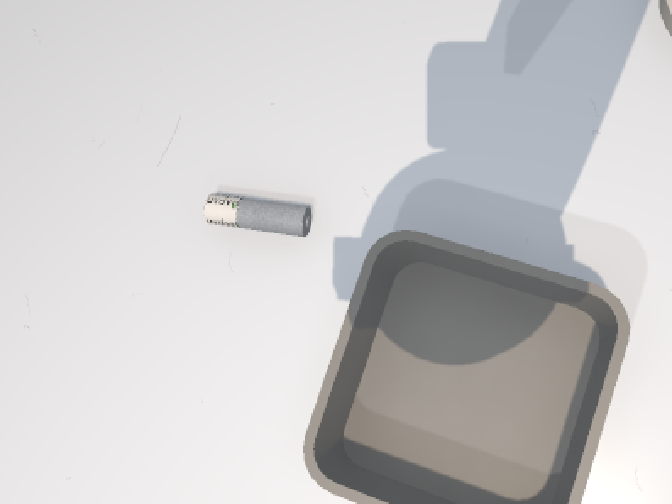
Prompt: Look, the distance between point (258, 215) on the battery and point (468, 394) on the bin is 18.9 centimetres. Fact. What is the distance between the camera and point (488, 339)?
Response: Roughly 46.8 centimetres

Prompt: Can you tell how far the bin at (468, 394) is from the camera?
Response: Roughly 46.4 centimetres

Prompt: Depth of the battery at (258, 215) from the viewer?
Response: Roughly 50.1 centimetres

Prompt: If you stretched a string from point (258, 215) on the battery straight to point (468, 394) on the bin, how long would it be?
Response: 18.9 centimetres

